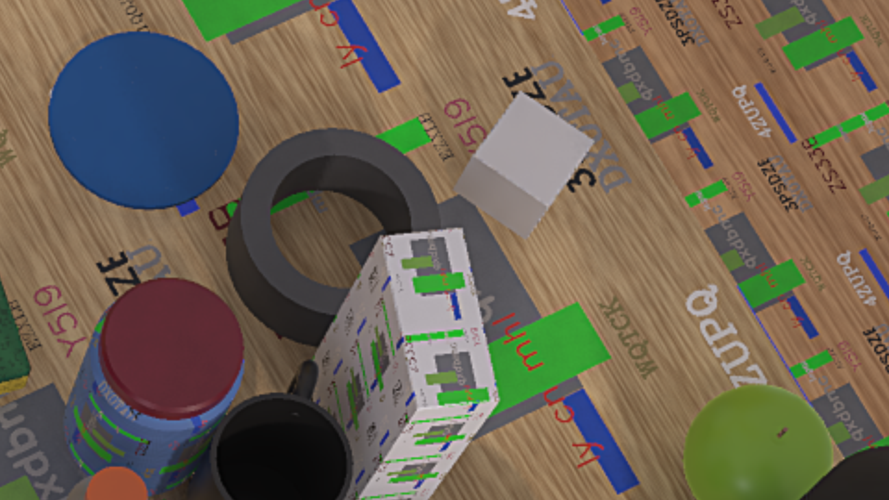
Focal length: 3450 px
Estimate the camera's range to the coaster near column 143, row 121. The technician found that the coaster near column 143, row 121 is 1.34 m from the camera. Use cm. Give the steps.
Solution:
Depth = 134.0 cm, as given
No estimate is needed, so the answer is 134.0 cm.
